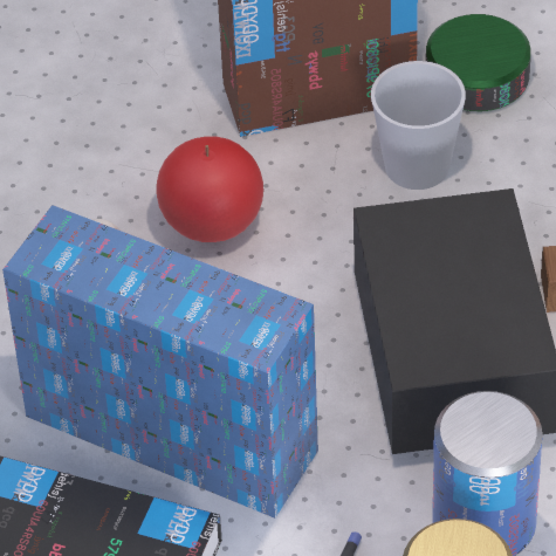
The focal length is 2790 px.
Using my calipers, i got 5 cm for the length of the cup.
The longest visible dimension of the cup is 5 cm.
